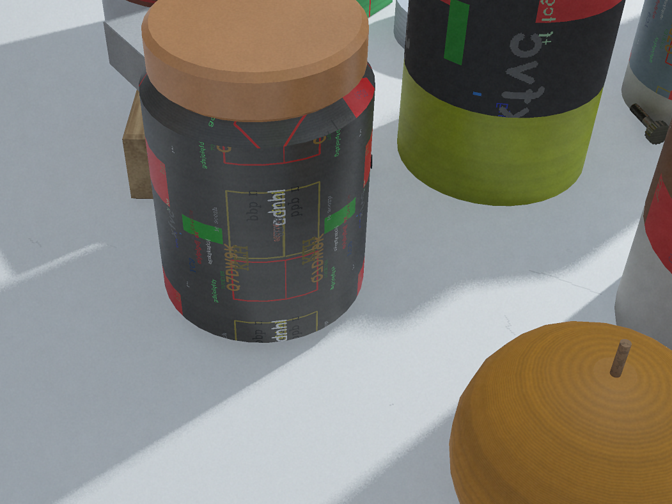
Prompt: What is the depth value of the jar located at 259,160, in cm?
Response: 24.7

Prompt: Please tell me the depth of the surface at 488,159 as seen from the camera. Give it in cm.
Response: 34.4

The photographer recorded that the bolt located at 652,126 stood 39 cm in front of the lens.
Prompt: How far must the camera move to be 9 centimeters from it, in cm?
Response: 30

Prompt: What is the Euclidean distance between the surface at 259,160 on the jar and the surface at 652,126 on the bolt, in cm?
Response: 20.8

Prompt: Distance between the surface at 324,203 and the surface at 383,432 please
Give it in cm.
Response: 7.1

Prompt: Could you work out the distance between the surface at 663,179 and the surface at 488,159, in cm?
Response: 8.3

